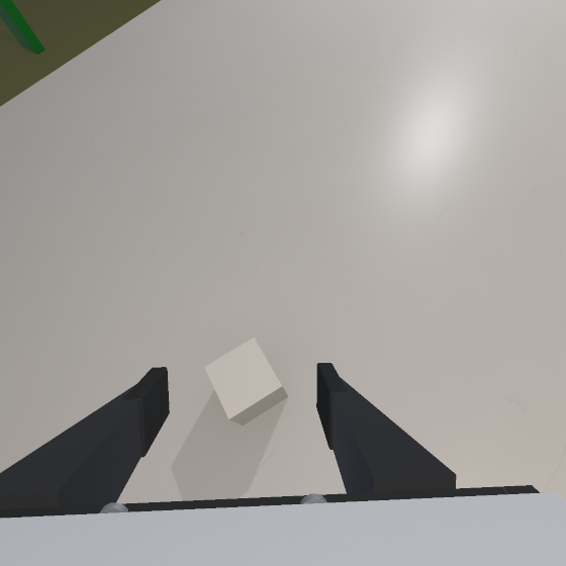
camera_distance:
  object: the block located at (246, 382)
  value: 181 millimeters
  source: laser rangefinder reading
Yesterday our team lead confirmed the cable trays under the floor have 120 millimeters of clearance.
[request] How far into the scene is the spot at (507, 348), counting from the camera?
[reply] 204 millimeters
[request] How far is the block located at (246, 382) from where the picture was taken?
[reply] 181 millimeters
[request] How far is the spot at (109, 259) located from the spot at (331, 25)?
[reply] 352 millimeters
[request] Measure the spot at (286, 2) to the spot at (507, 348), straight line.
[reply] 462 millimeters
